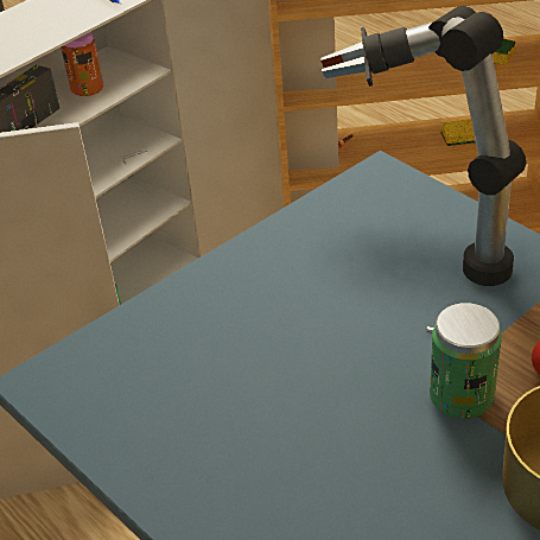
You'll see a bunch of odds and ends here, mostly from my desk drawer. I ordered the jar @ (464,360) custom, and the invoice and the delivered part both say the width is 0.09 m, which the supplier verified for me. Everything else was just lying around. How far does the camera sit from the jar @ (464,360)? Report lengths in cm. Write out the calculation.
True size ≈ 9.0 cm (as stated)
Endpoints: (432, 357), (497, 364)
Size in the image = √((497 - 432)² + (364 - 357)²) = 65 px
Focal length ≈ 1000 px
Depth = focal length · true size / size in the image = 1000 · 9.0 / 65 = 138.5 cm
